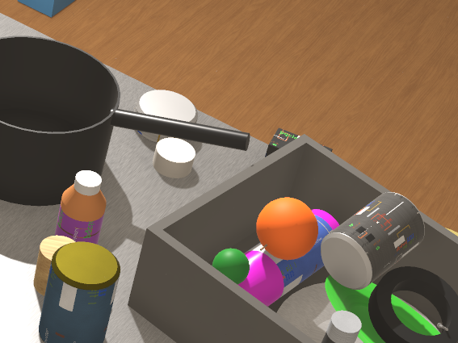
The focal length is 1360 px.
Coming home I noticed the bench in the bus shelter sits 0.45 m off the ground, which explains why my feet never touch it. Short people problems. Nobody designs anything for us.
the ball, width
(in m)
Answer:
0.04 m
